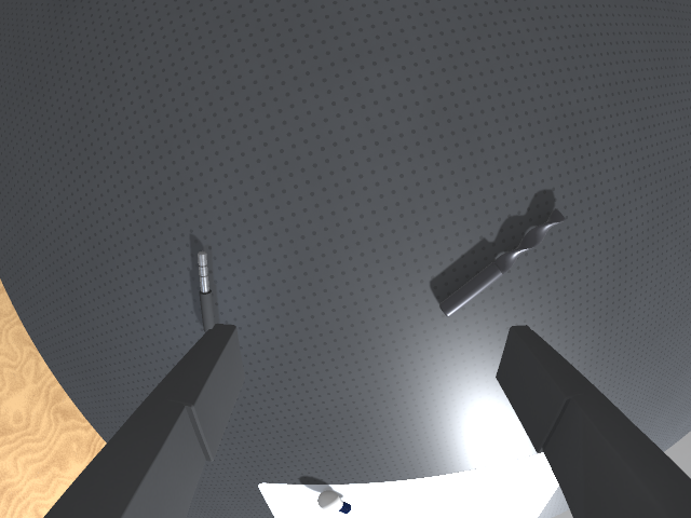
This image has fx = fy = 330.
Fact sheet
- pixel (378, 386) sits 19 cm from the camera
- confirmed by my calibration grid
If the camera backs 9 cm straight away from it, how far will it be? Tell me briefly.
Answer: Going by the figure you gave, it's 28 cm.
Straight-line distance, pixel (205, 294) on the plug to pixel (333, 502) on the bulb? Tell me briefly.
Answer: Straight line: 19.4 cm.
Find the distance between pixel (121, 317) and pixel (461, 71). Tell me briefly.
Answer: 24 cm
